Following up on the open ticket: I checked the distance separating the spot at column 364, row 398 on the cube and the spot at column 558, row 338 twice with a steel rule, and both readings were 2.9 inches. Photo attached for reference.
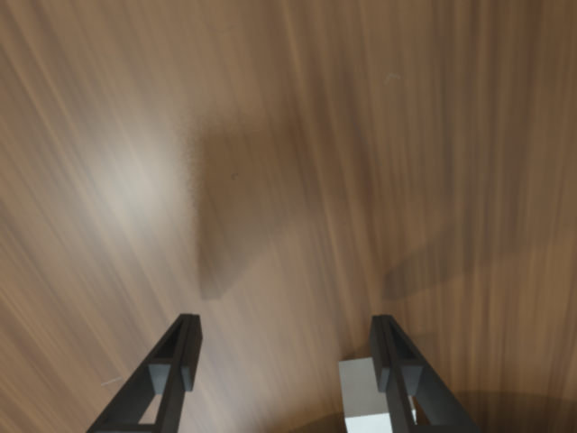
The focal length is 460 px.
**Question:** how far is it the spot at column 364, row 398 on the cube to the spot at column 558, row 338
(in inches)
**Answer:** 2.9 inches

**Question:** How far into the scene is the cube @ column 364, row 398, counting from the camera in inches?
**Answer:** 6.2 inches

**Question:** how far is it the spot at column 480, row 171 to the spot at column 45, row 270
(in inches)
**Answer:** 5.3 inches

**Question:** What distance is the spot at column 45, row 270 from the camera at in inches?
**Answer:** 5.8 inches

